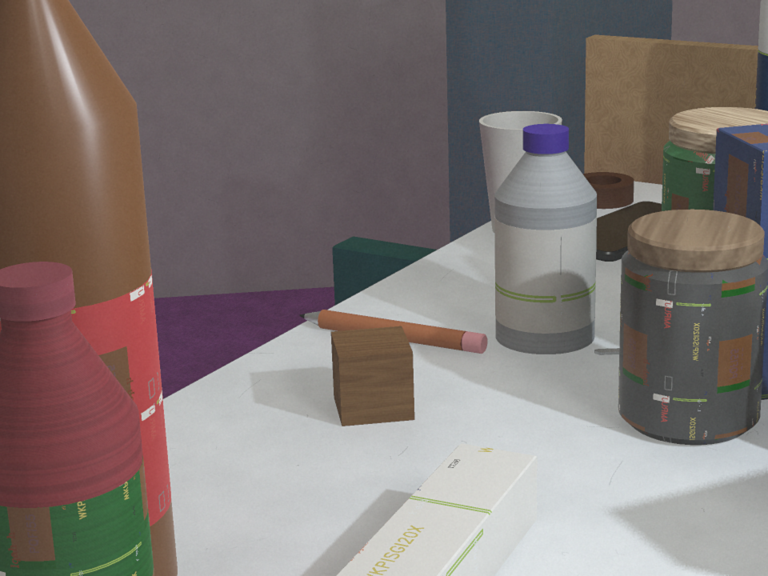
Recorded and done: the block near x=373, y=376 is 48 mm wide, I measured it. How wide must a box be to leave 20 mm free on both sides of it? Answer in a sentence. That would be 88 mm.
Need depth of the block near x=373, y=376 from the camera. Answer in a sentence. Seen from the camera, the block near x=373, y=376 lies at a depth of 875 mm.
